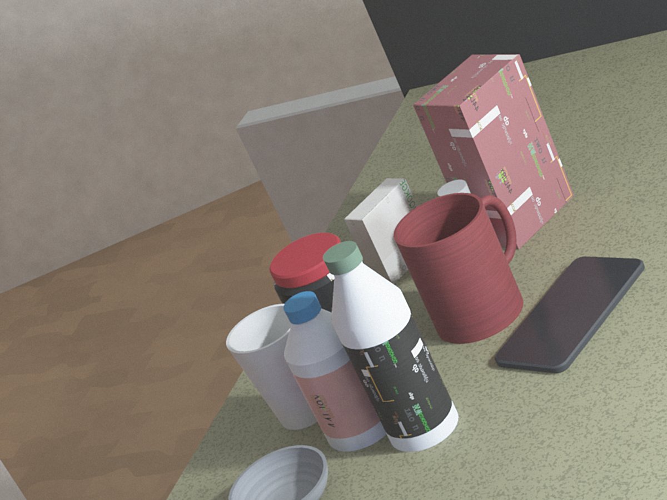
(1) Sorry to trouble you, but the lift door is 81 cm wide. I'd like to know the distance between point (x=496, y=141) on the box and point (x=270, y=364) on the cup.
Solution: roughly 32.4 cm
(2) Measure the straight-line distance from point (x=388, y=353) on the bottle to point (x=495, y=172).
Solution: roughly 30.3 cm
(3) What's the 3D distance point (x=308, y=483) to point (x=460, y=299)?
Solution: roughly 21.9 cm
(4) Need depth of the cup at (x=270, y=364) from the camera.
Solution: roughly 130.1 cm
